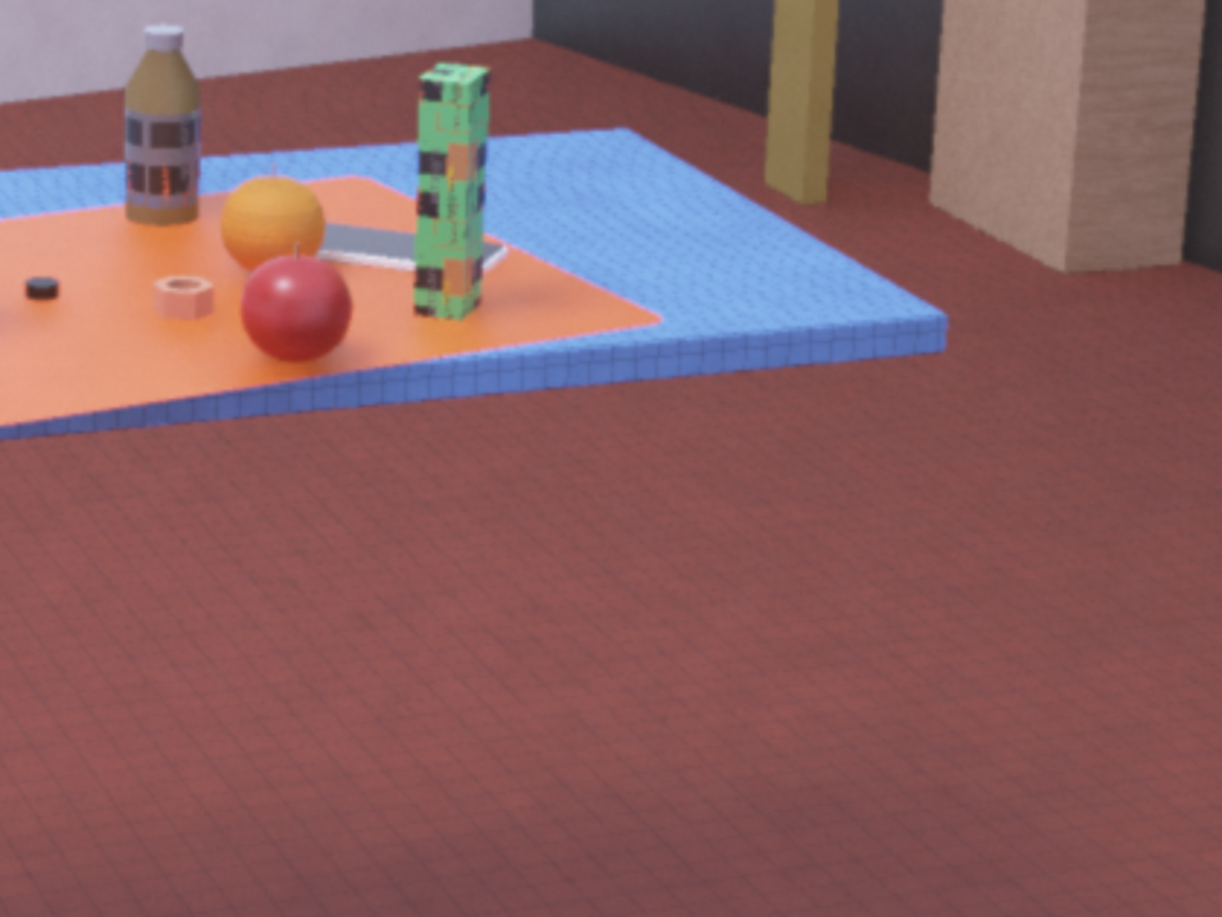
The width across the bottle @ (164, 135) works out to 6 cm.
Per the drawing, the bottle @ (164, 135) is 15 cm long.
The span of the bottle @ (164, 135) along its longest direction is 15 cm.
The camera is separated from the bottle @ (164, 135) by 271 cm.
